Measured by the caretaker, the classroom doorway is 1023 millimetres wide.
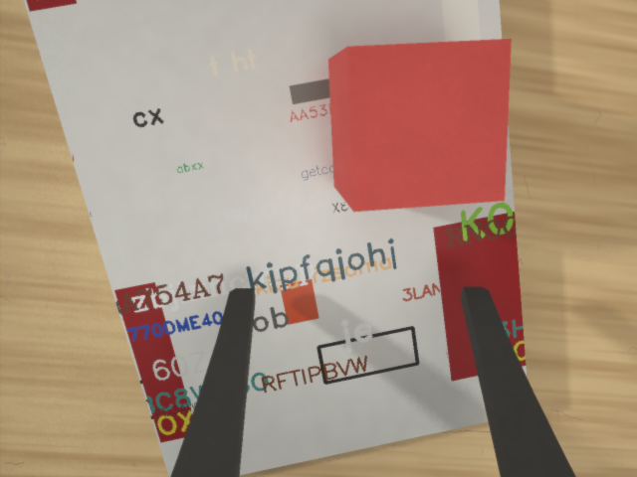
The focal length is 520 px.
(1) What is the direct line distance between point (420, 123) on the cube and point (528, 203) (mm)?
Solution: About 77 millimetres.
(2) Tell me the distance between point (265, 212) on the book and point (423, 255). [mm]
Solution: About 50 millimetres.
